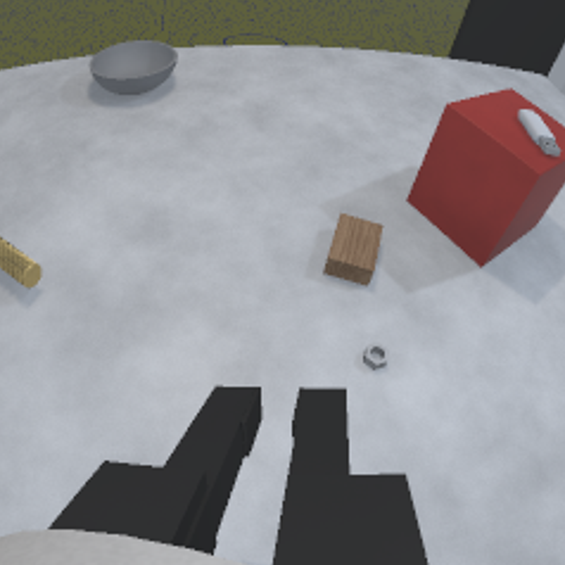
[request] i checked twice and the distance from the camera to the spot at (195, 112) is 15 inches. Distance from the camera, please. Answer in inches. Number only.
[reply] 15
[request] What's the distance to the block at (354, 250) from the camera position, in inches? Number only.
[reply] 11
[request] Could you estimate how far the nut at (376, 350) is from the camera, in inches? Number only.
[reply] 10
